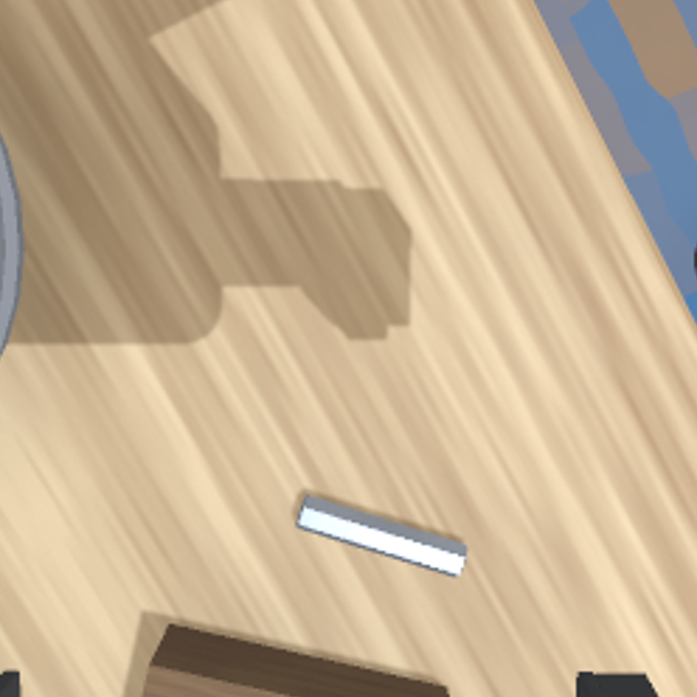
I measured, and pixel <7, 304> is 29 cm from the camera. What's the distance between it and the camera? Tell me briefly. That's given as 29 cm.
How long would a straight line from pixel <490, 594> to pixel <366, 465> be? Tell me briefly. Straight line: 5.5 cm.
